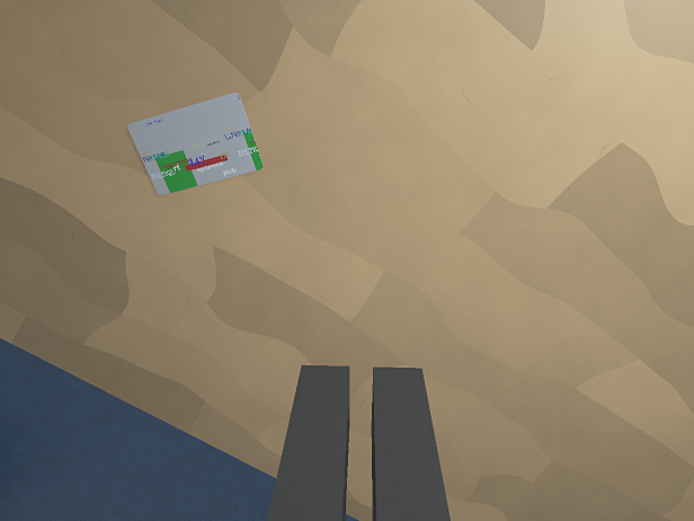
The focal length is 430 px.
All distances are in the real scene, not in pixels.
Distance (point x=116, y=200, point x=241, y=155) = 4.2 inches.
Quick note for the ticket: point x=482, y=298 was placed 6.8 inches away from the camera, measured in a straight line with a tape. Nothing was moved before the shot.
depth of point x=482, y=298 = 6.8 inches.
